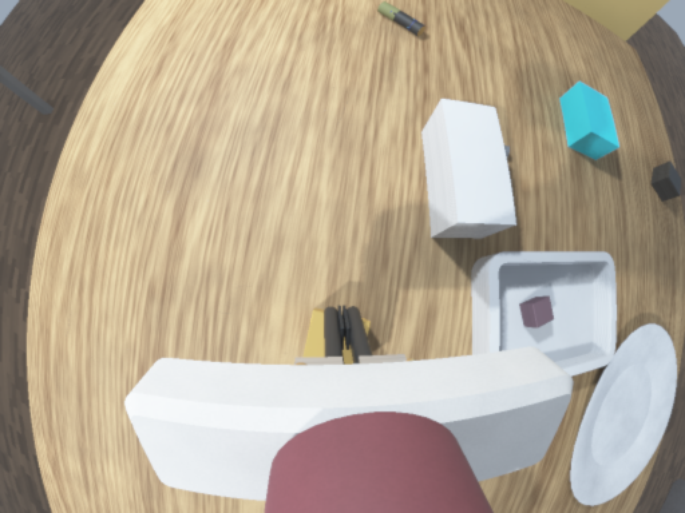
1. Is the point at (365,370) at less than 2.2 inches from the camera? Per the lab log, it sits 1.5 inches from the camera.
yes
